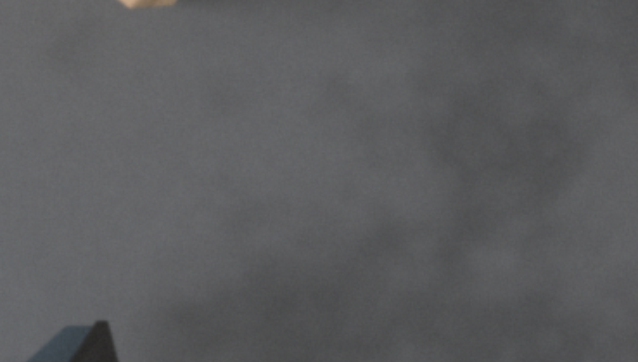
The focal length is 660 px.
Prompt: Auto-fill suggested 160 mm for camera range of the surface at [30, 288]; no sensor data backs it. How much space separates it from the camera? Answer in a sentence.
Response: The surface at [30, 288] sits about 114 mm away.

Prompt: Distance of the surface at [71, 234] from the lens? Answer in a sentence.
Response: I'd say 112 mm.

